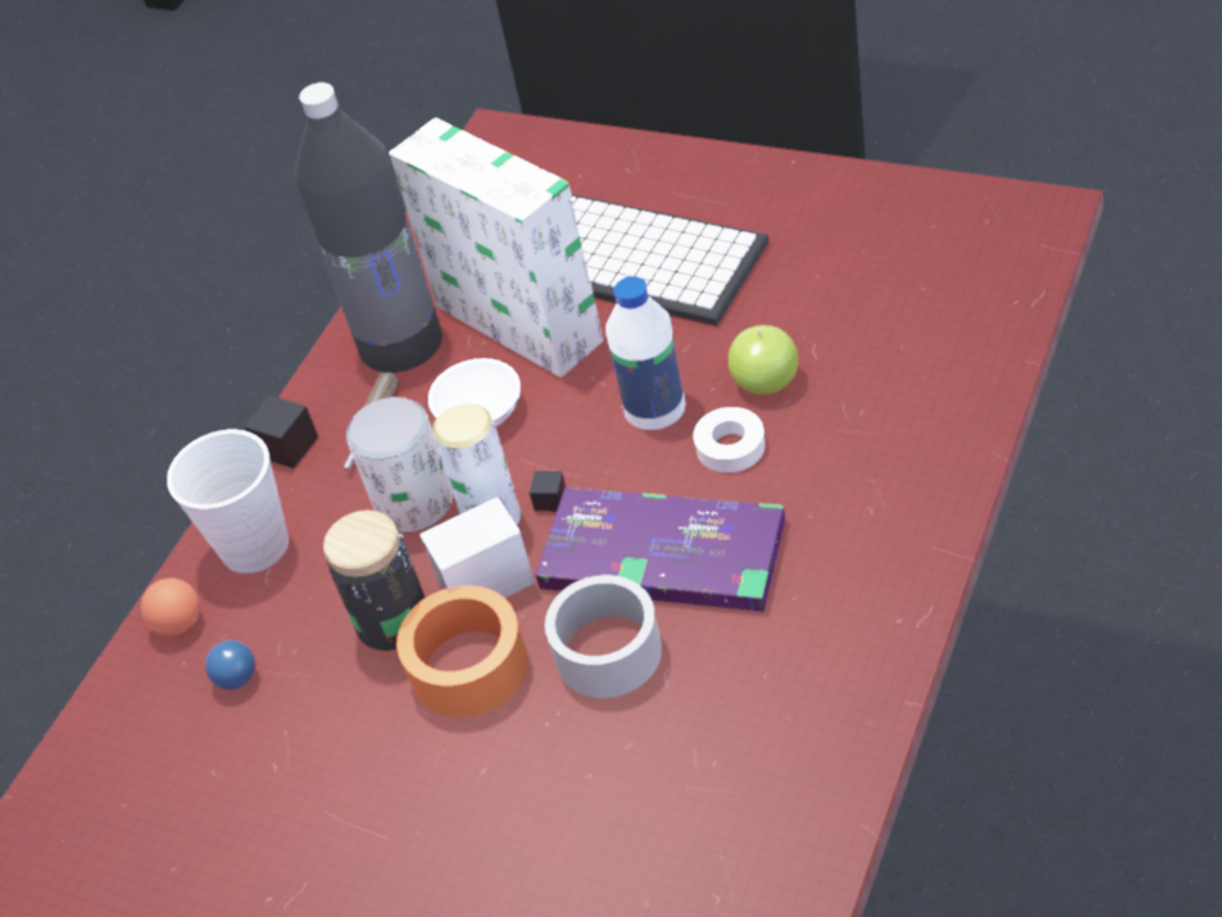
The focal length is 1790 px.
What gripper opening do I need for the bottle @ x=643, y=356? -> 0.06 meters
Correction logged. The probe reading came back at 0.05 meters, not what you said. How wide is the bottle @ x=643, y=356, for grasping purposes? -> 0.05 meters
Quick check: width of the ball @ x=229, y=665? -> 0.04 meters
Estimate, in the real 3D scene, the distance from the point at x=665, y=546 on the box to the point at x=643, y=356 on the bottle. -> 0.16 meters
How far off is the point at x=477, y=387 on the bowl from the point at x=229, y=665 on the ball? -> 0.34 meters
